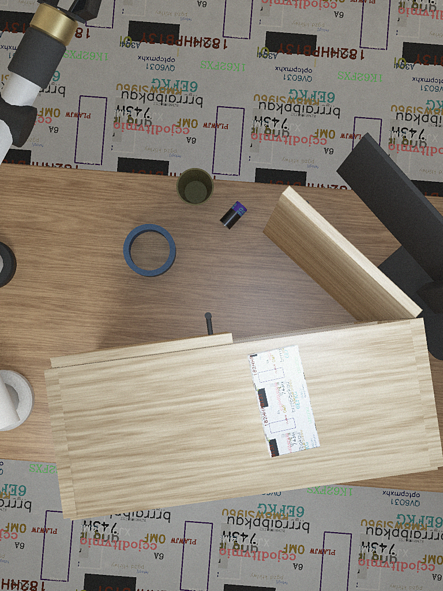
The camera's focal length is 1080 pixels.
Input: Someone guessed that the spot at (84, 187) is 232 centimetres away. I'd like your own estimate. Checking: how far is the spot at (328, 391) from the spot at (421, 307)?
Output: My estimate is 64 centimetres.
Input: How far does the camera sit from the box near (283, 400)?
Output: It's roughly 137 centimetres from the lens.
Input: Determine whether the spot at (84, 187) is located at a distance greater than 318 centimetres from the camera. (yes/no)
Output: no
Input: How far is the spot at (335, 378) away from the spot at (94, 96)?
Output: Around 166 centimetres, point to point.
